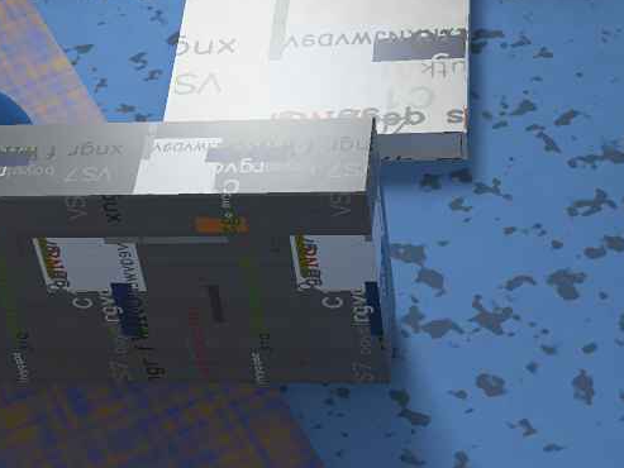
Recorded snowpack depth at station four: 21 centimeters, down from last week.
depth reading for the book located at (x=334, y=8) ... 81 centimeters.
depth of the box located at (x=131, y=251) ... 64 centimeters.
